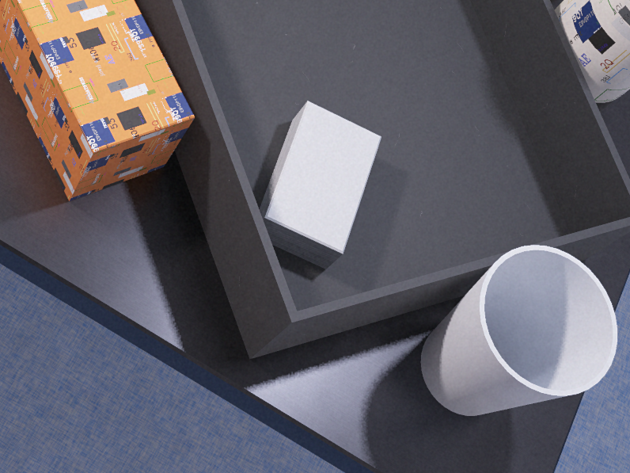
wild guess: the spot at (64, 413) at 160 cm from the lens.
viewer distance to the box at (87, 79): 71.5 cm.
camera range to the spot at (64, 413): 148 cm.
